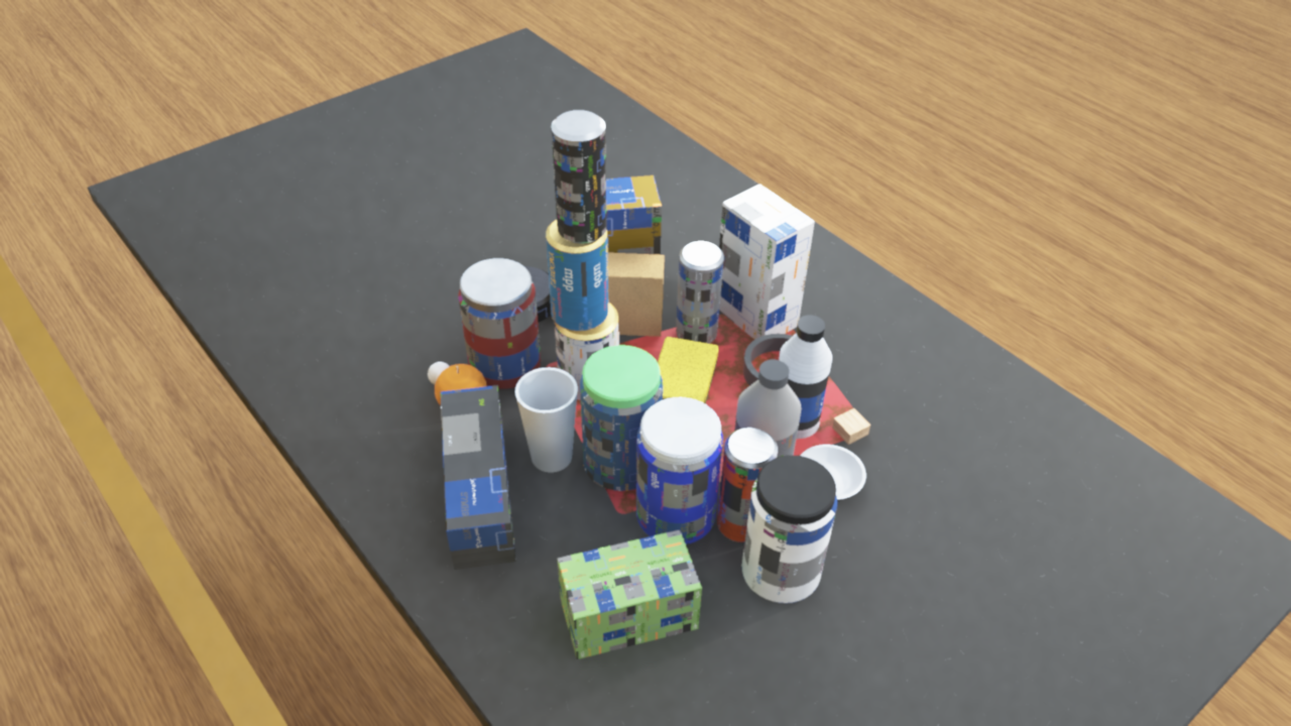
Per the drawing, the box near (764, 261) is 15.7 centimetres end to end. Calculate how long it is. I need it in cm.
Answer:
15.7 centimetres
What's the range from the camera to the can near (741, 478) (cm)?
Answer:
89.8 centimetres
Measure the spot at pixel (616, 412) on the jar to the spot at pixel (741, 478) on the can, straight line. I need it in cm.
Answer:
12.3 centimetres
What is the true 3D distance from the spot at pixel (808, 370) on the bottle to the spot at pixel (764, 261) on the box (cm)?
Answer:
14.5 centimetres
